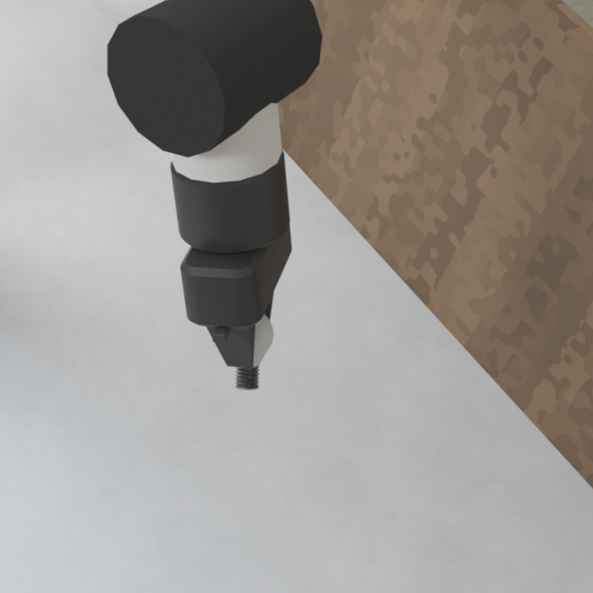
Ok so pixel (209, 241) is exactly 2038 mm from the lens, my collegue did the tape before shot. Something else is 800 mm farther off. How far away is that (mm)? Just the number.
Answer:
2838
